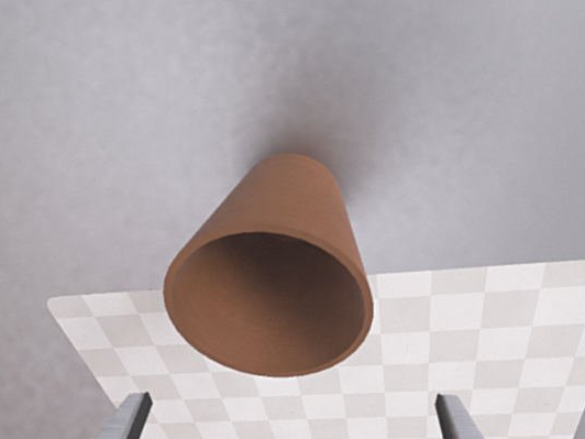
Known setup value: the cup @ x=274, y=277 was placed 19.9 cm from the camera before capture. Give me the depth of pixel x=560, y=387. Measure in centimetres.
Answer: roughly 26.7 cm
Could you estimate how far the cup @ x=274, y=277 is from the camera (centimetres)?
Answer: 19.9 cm
